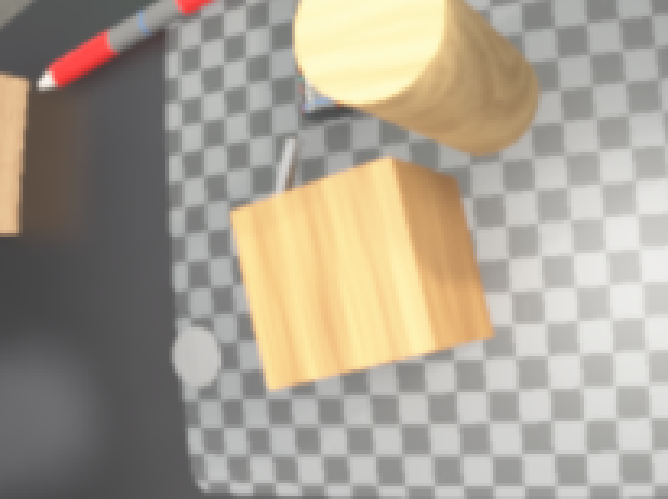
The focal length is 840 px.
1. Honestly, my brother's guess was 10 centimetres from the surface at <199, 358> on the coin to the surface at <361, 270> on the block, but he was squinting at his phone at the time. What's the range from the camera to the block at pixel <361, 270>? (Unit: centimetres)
Approximately 22.6 centimetres.
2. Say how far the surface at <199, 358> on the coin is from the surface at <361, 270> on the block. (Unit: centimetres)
It's about 11.1 centimetres.
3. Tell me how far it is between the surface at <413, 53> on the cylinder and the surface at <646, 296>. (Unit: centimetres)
Roughly 11.1 centimetres.
